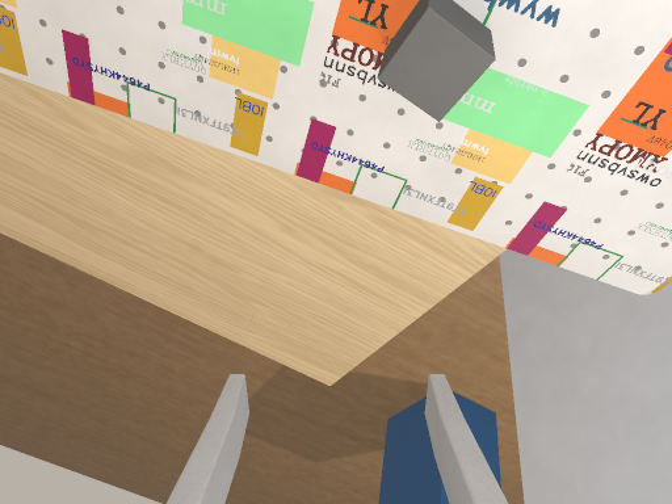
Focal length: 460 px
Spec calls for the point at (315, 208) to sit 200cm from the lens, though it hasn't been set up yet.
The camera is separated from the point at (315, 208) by 41.5cm.
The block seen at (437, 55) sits 26cm from the camera.
